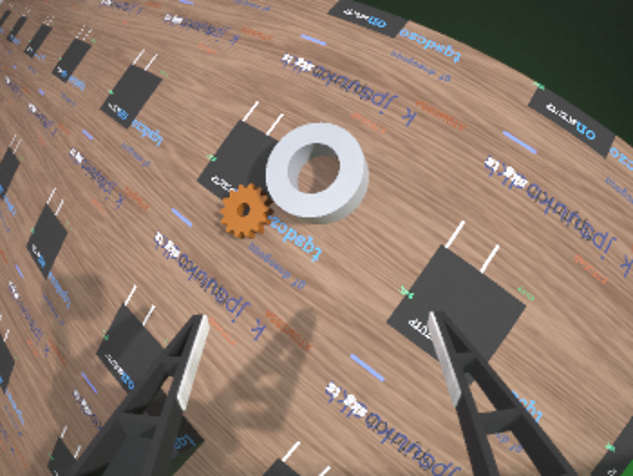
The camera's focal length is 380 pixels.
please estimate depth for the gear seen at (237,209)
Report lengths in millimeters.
240
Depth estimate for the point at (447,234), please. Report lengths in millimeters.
208
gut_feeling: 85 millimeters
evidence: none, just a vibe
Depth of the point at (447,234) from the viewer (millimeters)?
208
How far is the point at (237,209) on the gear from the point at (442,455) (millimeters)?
196
